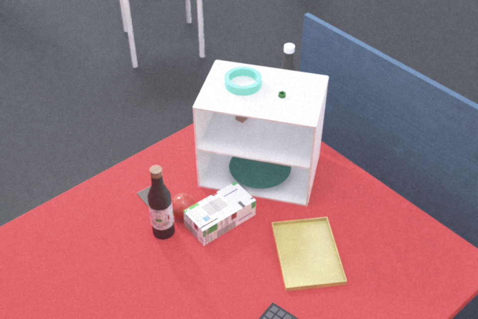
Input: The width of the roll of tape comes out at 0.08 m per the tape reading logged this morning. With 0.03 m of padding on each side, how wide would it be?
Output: 0.14 m
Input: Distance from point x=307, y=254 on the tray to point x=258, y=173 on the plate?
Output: approximately 0.26 m
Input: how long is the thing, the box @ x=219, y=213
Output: approximately 0.15 m
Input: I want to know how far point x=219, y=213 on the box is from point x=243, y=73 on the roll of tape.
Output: approximately 0.31 m
